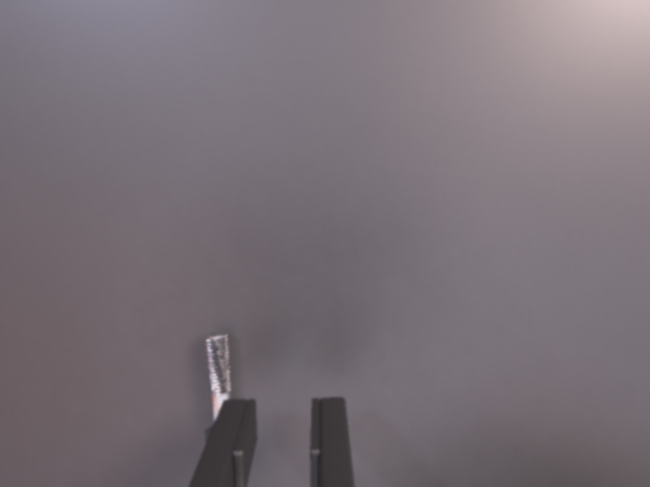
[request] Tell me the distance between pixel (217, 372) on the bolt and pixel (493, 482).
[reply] A straight line from pixel (217, 372) on the bolt to pixel (493, 482) would be 8.8 centimeters long.
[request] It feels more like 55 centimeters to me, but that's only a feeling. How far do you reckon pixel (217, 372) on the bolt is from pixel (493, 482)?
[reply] Going straight from pixel (217, 372) on the bolt to pixel (493, 482) covers 8.8 centimeters.
